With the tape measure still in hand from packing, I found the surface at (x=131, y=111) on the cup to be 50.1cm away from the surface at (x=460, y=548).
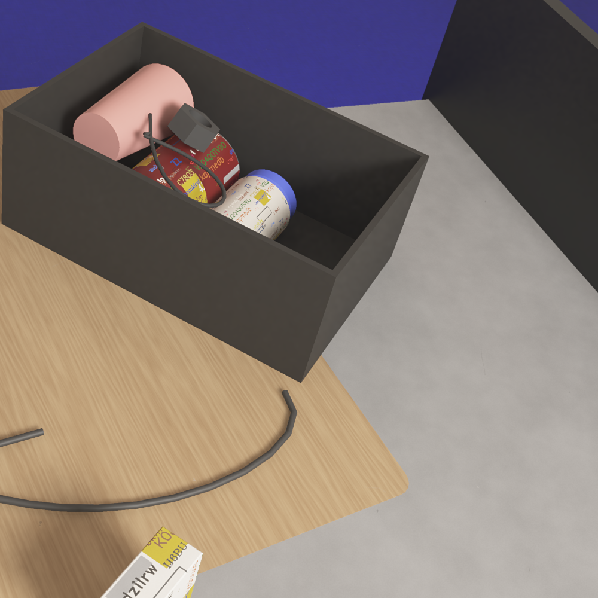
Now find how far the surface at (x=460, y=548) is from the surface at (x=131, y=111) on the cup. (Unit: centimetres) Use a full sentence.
In the real scene, the surface at (x=131, y=111) on the cup and the surface at (x=460, y=548) are separated by 50.1cm, point to point.

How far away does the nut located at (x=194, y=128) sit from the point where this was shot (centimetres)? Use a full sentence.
Seen from the camera, the nut located at (x=194, y=128) lies at a depth of 93.5cm.

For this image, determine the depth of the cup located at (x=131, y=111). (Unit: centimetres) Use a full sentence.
The cup located at (x=131, y=111) is at a depth of 93.9cm.

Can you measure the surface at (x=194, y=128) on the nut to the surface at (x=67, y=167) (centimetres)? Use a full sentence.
A string stretched from the surface at (x=194, y=128) on the nut to the surface at (x=67, y=167) would measure 13.1cm.

